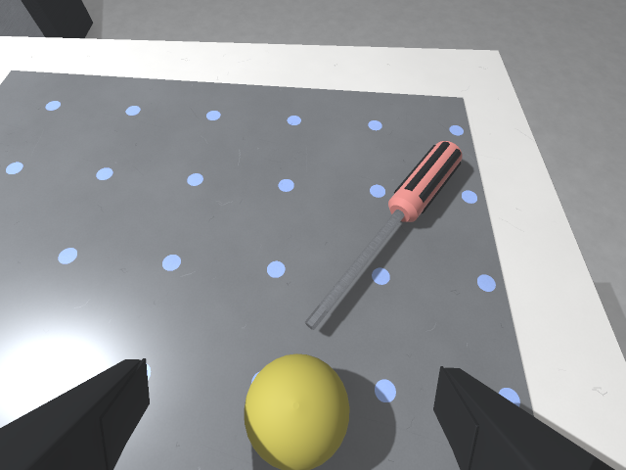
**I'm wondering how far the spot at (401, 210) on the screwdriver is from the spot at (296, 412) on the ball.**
11.5 centimeters

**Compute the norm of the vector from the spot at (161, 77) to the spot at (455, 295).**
24.8 centimeters

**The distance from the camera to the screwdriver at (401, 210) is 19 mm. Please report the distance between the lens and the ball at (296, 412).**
11.5 centimeters

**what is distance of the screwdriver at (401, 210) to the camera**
Roughly 18.7 centimeters. The 19 mm figure must have the wrong number or unit.

